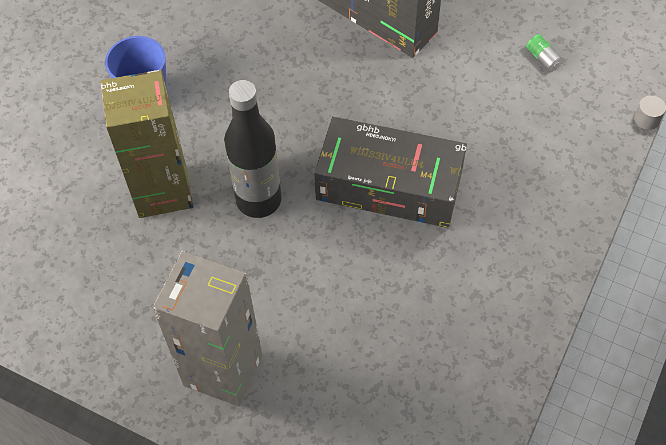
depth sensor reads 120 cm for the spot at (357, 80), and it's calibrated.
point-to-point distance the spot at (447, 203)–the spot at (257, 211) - 20.2 cm
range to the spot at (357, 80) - 120 cm
